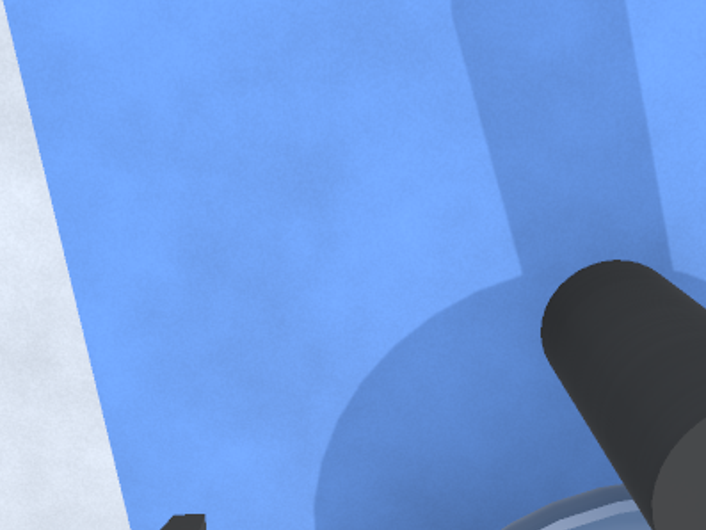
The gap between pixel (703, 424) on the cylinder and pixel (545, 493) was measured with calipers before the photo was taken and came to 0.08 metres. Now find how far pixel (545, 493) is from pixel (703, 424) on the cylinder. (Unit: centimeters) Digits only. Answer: 8
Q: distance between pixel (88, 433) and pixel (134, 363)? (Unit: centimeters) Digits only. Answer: 1.9
